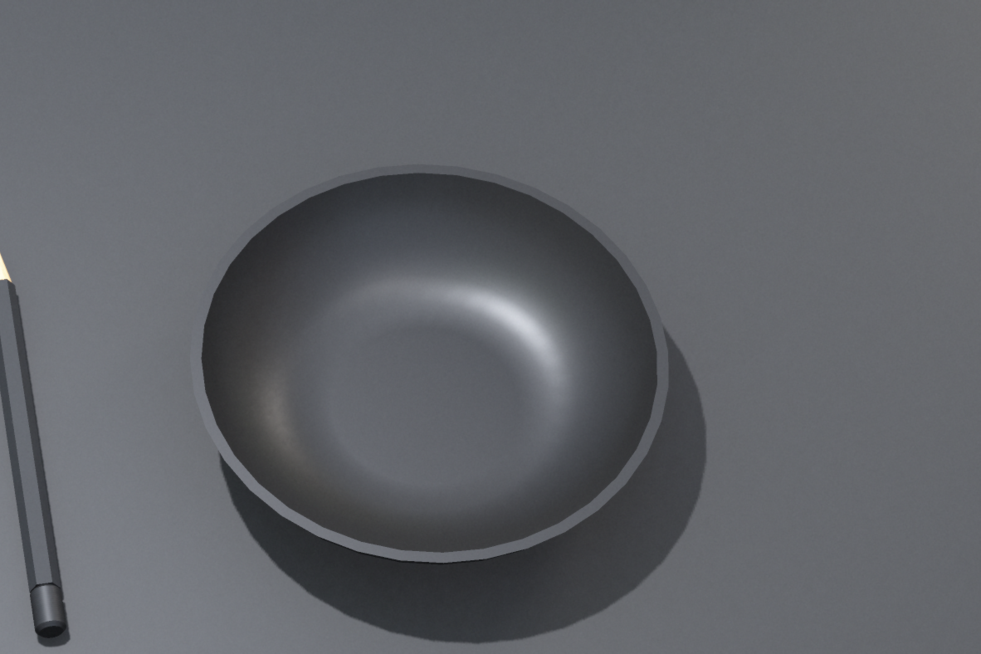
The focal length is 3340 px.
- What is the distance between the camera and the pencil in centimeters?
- 88 cm
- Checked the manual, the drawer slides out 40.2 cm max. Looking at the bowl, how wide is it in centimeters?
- 12.6 cm
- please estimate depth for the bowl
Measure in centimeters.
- 90.6 cm
